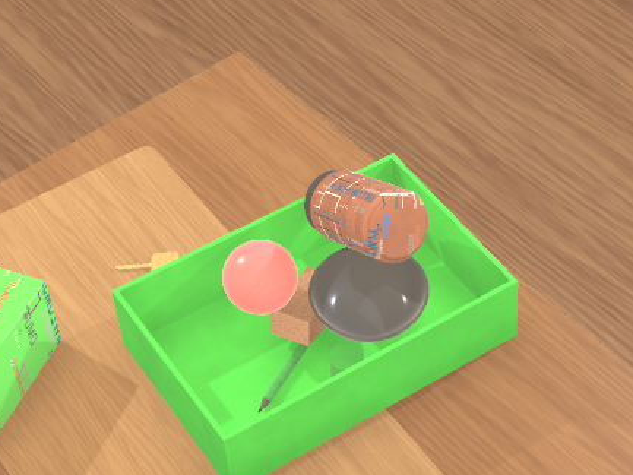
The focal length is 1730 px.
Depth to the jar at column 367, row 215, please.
The camera is 1.49 meters from the jar at column 367, row 215.

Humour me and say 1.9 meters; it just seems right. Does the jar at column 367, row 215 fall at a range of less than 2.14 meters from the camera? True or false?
true

